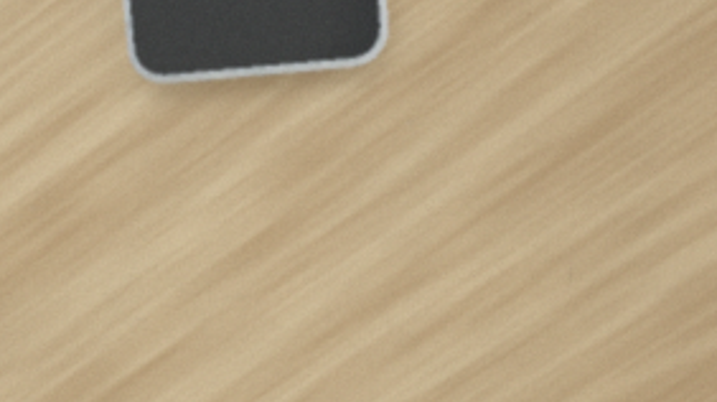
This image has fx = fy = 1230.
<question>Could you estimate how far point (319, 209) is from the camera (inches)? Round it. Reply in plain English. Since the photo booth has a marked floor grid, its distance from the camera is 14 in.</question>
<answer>No need to estimate: it's 14 in.</answer>
